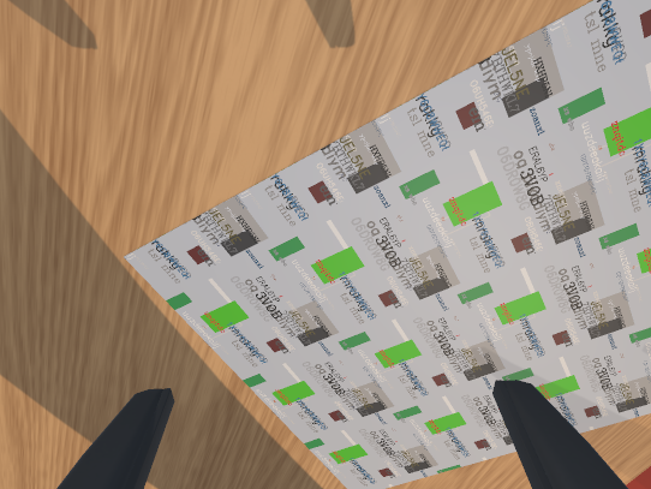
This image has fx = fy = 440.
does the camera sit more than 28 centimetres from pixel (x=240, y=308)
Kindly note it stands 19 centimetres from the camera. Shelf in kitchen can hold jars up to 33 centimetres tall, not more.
No.
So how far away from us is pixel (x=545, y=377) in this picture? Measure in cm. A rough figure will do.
That's 21 centimetres.
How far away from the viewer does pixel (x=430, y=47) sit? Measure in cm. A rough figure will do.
That's 13 centimetres.
